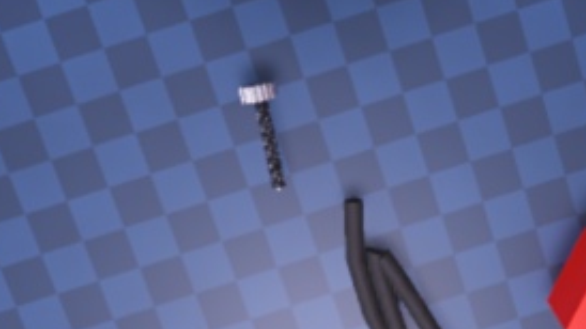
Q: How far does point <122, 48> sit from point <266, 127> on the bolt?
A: Estimated: 2.1 inches.
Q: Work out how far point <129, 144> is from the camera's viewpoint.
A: 12.4 inches or so.
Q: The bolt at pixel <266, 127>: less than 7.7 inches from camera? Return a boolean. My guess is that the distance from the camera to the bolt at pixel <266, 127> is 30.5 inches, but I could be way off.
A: false
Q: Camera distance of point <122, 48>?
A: Maybe 12.1 inches.
